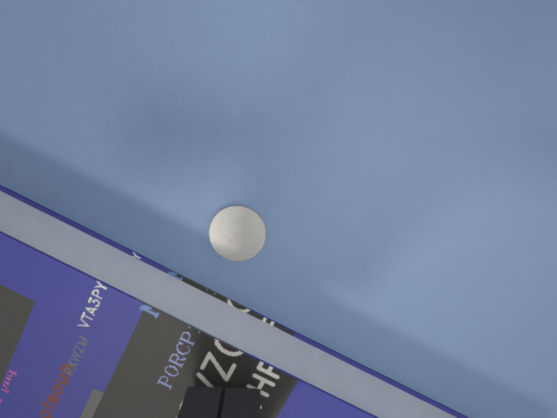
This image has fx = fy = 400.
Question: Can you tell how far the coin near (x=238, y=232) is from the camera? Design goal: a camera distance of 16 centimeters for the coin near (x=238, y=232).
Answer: 12.8 centimeters.

